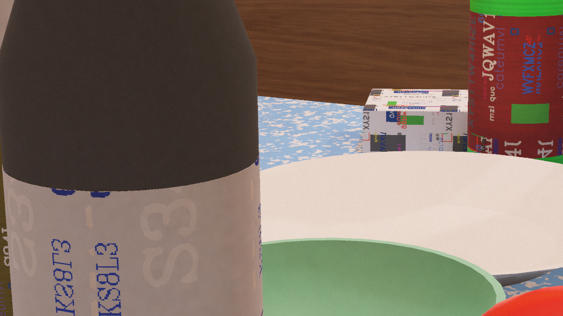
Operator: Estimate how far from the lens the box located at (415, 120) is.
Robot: ~76.4 cm
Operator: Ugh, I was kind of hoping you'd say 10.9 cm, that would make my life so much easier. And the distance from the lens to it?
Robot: ~76.4 cm
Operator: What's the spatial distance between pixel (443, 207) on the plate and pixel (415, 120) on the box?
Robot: ~13.1 cm
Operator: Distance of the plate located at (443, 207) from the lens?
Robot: ~64.2 cm
